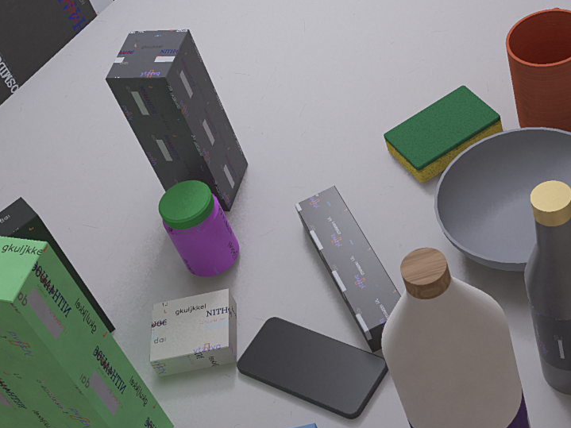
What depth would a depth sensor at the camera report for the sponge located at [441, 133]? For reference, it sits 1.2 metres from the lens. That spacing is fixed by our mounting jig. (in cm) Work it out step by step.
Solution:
Depth ≈ 120.0 cm (from the question)
There's nothing to calculate: the depth is 120.0 cm.
